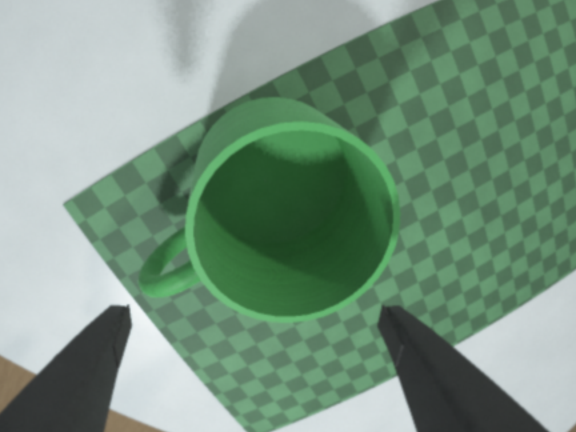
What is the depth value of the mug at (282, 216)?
Approximately 238 millimeters
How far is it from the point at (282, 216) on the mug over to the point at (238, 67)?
Approximately 84 millimeters
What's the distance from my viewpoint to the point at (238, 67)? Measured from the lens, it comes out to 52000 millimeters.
I think there's been a mix-up: it looks like 209 millimeters, not 52000 millimeters.
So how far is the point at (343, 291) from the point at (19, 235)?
Approximately 189 millimeters
